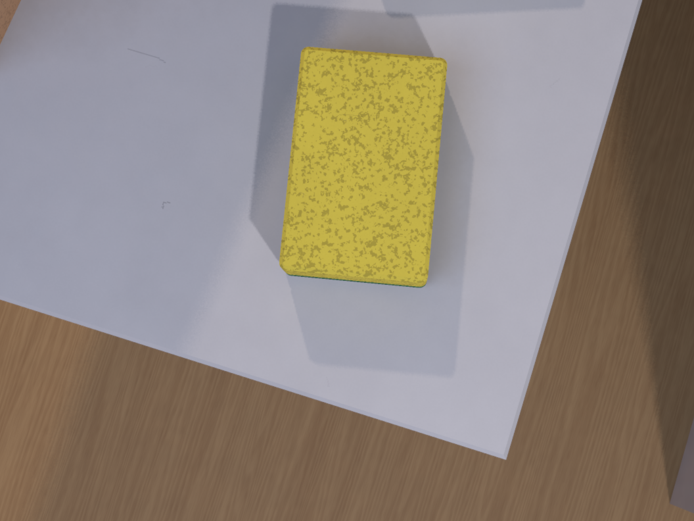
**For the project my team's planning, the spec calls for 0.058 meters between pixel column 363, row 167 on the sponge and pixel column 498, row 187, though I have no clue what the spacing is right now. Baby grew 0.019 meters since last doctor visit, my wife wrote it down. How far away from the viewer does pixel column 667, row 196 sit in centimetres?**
143.8

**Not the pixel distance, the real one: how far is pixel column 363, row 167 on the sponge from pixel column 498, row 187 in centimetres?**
7.4

